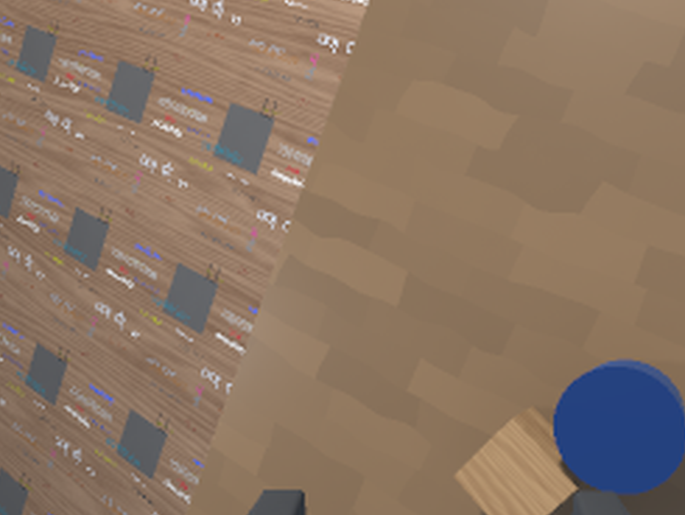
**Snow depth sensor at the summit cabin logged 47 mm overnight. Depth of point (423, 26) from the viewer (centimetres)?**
27.9

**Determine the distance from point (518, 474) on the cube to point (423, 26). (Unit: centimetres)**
20.3

